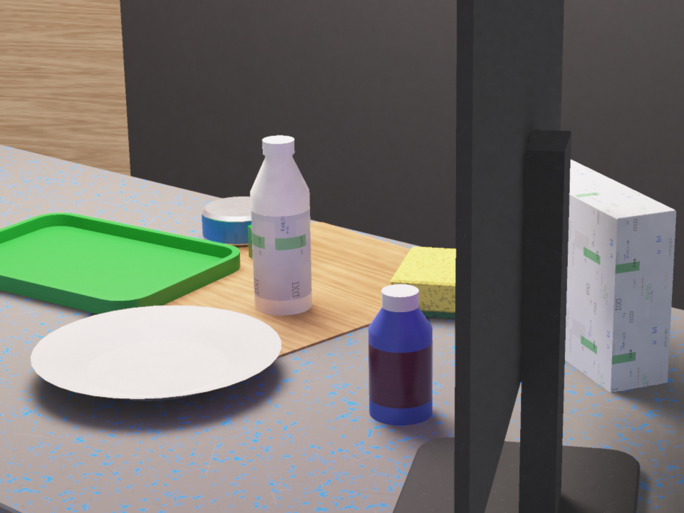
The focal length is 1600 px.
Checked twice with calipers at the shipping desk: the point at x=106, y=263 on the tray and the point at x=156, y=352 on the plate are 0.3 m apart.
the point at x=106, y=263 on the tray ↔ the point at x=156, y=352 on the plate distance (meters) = 0.3
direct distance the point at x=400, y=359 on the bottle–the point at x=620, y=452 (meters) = 0.2
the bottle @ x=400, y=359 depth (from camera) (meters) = 1.4
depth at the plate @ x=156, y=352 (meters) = 1.6
